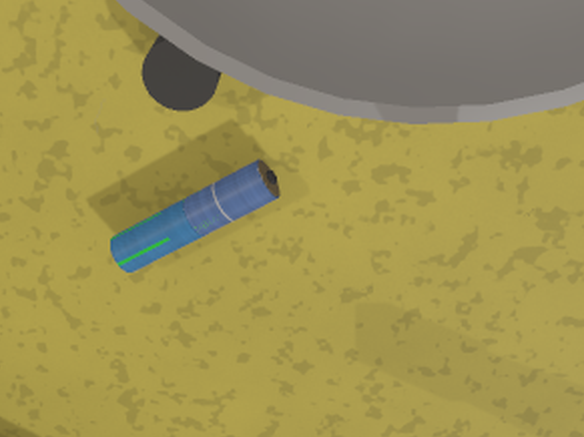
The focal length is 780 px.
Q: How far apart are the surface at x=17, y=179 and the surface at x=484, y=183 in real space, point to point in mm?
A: 116
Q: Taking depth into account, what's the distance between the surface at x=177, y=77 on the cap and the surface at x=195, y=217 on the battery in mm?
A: 36
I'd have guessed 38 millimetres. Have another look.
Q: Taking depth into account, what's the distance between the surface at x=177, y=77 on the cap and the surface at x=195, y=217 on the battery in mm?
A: 36
